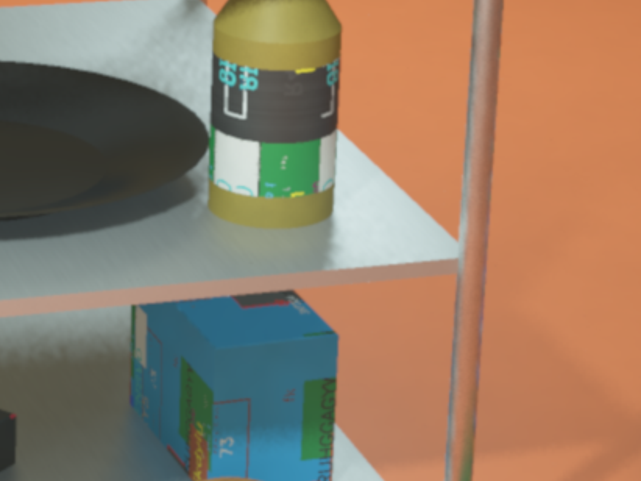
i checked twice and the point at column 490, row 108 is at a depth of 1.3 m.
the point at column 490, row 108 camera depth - 1.3 m
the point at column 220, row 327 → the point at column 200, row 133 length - 0.1 m
